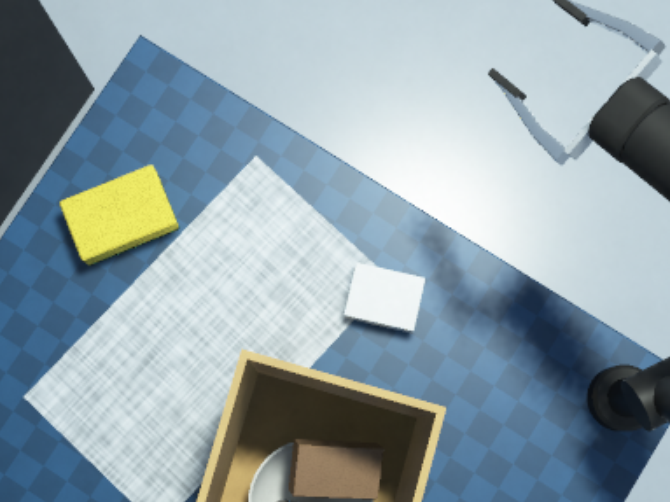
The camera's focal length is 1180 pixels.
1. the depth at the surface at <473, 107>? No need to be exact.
2 m.
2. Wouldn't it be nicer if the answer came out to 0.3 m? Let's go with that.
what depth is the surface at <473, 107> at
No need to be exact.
2 m.
